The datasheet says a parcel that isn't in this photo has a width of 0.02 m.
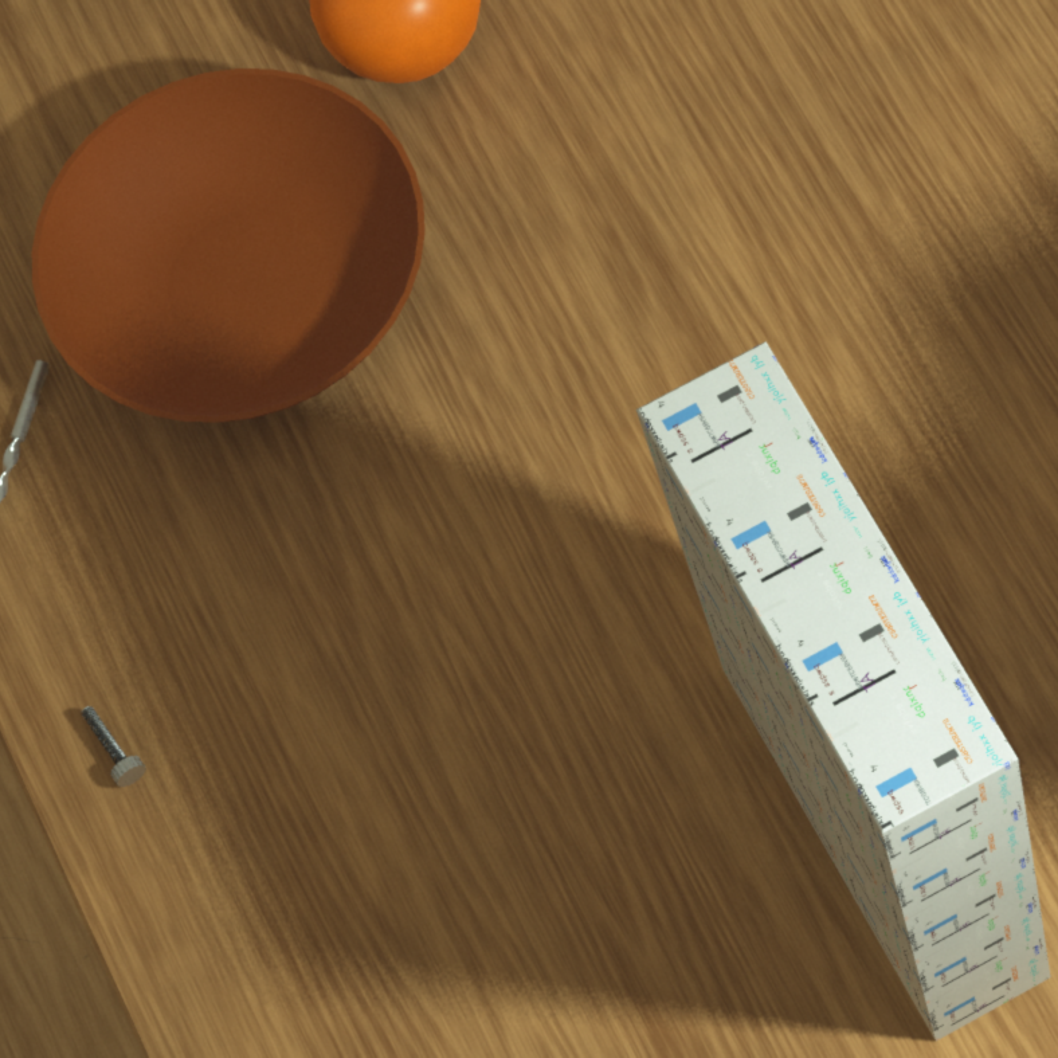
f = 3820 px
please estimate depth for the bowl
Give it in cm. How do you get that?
True size ≈ 17.9 cm
Endpoints: (45, 328), (410, 163)
Size in the image = √((410 − 45)² + (328 − 163)²) = 401 px
Depth = focal length × true size / size in the image = 3820 × 17.9 / 401 = 170.5 cm
